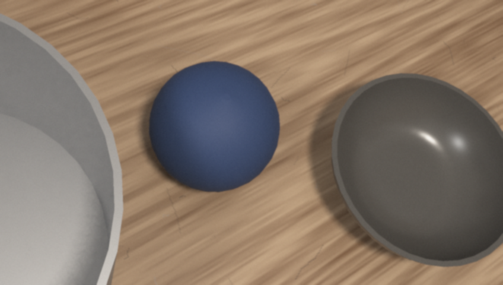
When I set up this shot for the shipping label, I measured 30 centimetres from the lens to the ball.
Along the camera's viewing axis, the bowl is 40.1 centimetres out.
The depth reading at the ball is 30 centimetres.
